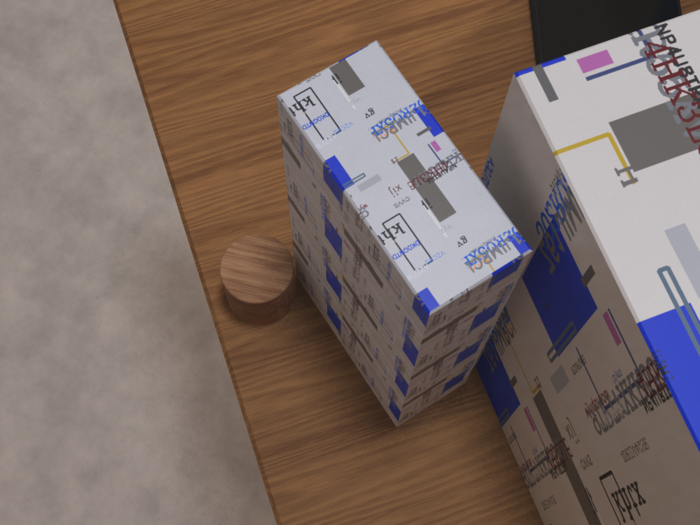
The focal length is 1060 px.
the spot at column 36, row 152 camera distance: 144.5 cm.
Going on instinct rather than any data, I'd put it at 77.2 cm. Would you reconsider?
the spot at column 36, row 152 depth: 144.5 cm.
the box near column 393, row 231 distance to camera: 31.8 cm.
